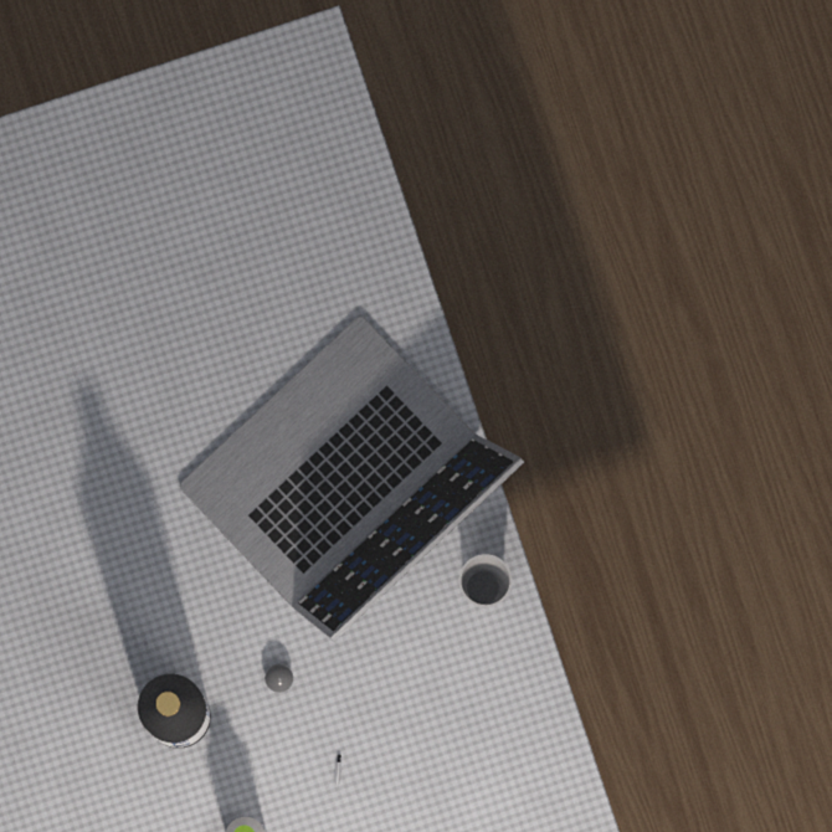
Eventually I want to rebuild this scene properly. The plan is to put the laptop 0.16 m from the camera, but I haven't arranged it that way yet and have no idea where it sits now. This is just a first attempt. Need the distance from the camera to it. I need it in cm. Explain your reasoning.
Physical size ≈ 34.6 cm
Edges: (252, 566), (435, 394)
Size in the image = √((435 - 252)² + (566 - 394)²) = 251 px
Focal length ≈ 3830 px
Distance = focal length × physical size / size in the image = 3830 × 34.6 / 251 = 528.0 cm
